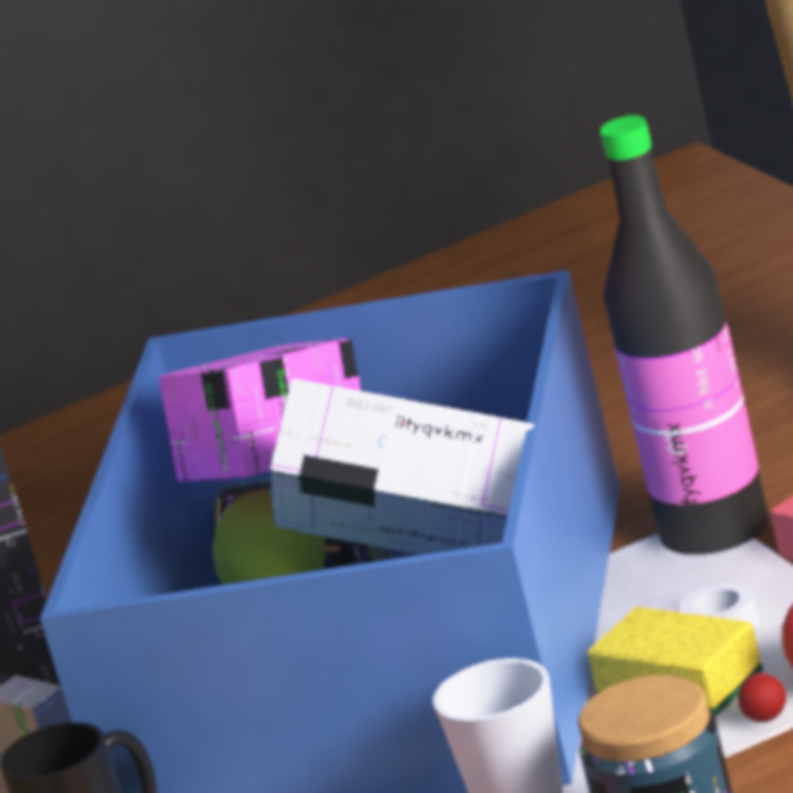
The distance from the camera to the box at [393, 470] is 2.83 m.
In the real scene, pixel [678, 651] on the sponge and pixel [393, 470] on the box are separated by 0.21 m, point to point.
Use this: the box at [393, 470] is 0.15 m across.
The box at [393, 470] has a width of 0.15 m.
